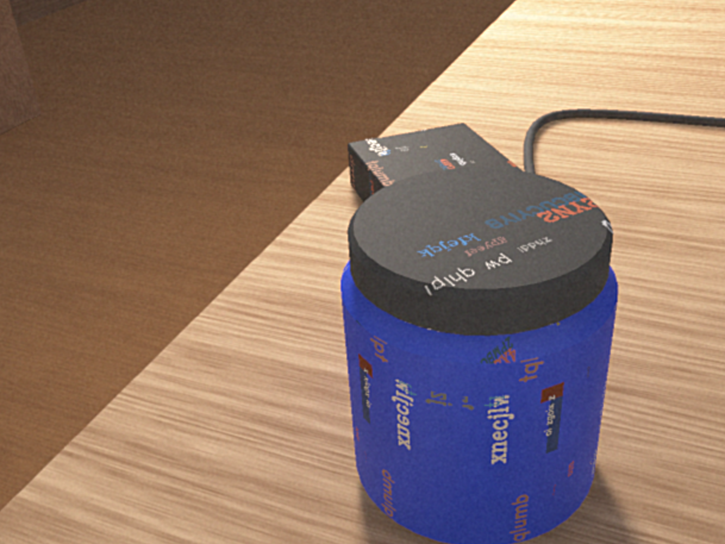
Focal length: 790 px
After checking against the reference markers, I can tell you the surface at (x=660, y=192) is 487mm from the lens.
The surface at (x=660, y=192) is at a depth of 487mm.
